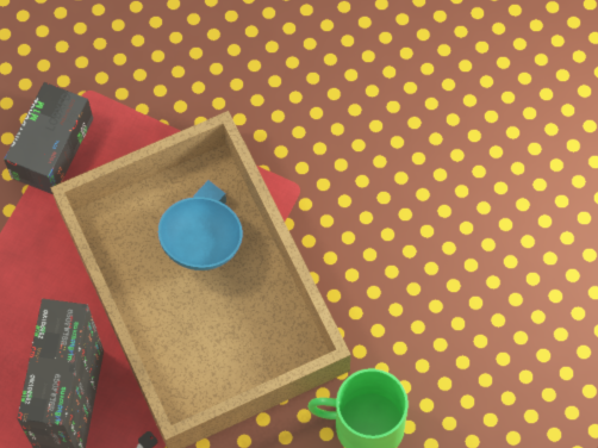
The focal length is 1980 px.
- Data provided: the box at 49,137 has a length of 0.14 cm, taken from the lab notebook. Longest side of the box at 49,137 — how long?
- That 0.14 cm doesn't fit this picture. I'd estimate 0.14 meters.
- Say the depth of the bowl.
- Estimated at 2.66 meters.
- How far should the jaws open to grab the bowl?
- Roughly 0.11 meters.
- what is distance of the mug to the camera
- 2.59 meters.
